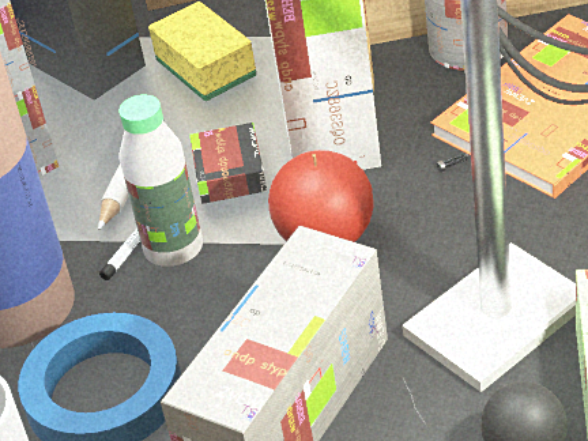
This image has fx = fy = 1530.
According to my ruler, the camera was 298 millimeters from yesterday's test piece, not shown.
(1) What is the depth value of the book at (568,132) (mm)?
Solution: 1236 millimeters
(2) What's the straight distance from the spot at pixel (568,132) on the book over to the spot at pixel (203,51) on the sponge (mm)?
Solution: 328 millimeters
